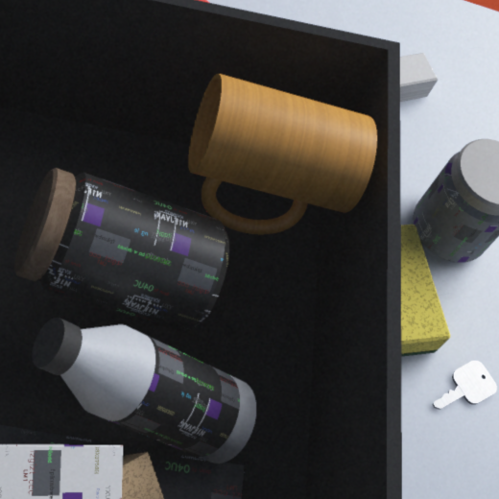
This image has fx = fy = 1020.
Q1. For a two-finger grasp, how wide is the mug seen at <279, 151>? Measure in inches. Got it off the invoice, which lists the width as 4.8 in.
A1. 4.8

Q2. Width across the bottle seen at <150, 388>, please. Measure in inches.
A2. 2.1

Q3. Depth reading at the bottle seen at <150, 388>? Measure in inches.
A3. 23.6

